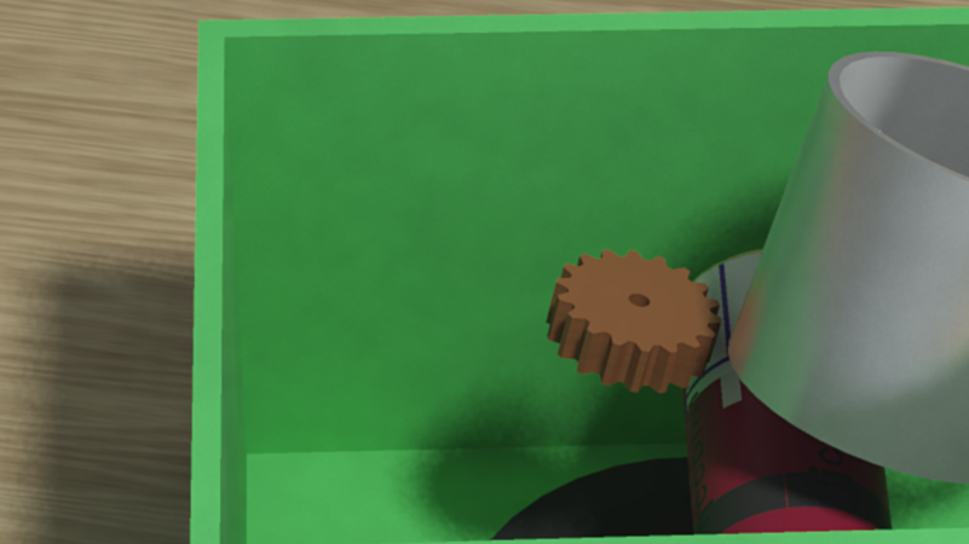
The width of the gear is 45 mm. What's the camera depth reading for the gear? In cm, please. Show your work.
True span = 4.5 cm, as given
Edge pixels: (552, 300), (715, 341)
Span in pixels = sqrt((715 - 552)^2 + (341 - 300)^2) = 168 px
Focal length: about 4170 px
Depth = focal length * true span / span in pixels = 4170 * 4.5 / 168 = 111.7 cm
